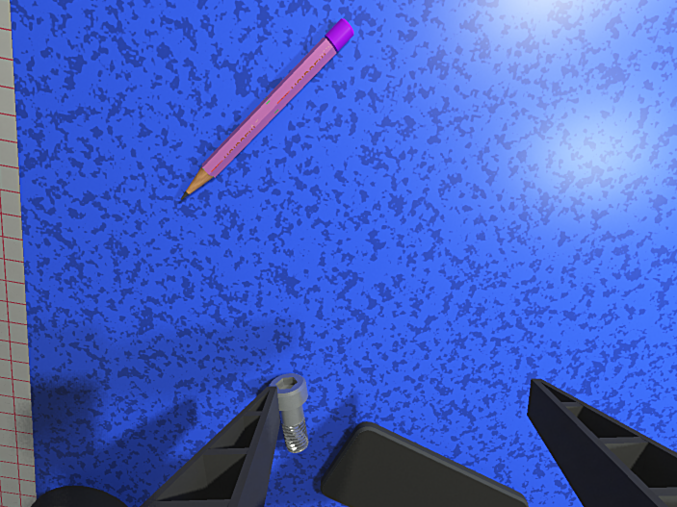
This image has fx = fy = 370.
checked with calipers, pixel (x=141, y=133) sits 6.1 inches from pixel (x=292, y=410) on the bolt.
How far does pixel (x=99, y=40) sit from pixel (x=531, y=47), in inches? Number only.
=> 7.4
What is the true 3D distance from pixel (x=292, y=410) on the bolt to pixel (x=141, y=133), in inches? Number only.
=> 6.1
